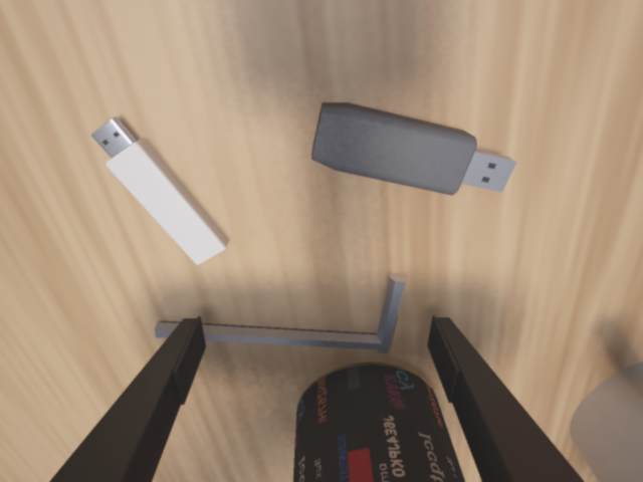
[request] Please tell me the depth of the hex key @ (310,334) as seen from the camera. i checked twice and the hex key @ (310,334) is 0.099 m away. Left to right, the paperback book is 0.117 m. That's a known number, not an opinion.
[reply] According to the information above, 0.099 m.
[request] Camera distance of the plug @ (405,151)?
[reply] 0.069 m from the camera.
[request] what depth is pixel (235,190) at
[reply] The camera is 0.082 m from pixel (235,190).
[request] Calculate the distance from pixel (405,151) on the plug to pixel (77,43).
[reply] It comes to 0.064 m.
